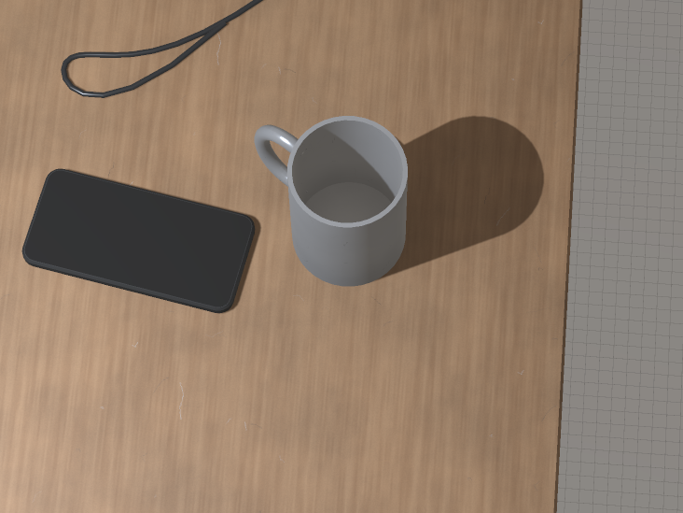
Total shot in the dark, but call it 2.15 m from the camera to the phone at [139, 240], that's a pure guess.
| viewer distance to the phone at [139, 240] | 1.71 m |
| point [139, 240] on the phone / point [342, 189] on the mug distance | 0.14 m |
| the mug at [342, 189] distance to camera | 1.72 m |
